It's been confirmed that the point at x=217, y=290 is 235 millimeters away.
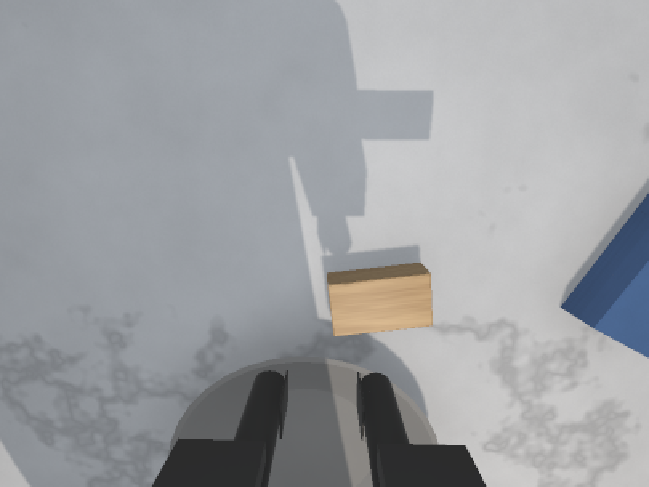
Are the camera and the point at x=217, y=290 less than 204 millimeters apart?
no
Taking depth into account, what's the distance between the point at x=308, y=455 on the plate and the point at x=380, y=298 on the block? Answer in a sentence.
Taking depth into account, the point at x=308, y=455 on the plate and the point at x=380, y=298 on the block are 146 millimeters apart.
